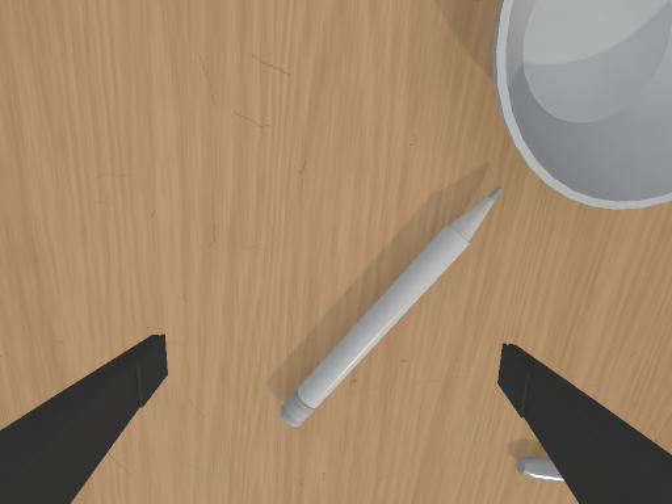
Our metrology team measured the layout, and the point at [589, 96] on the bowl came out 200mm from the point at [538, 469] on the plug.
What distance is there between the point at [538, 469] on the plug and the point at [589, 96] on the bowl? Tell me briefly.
I get 200mm.
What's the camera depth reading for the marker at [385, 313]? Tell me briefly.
191mm from the camera.
